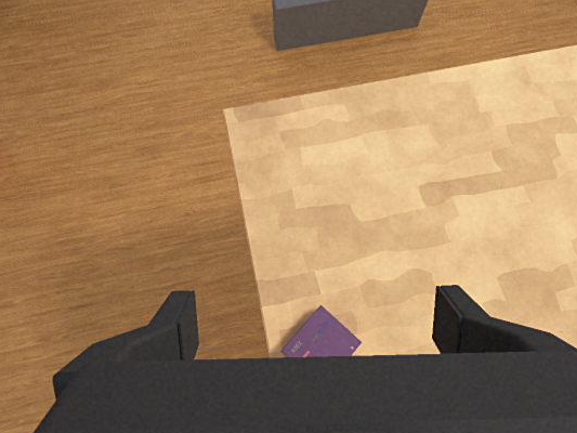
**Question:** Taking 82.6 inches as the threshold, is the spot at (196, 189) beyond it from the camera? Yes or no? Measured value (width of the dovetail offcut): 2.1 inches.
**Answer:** No.

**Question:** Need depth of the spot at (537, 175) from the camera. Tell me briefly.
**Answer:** Around 21 inches.

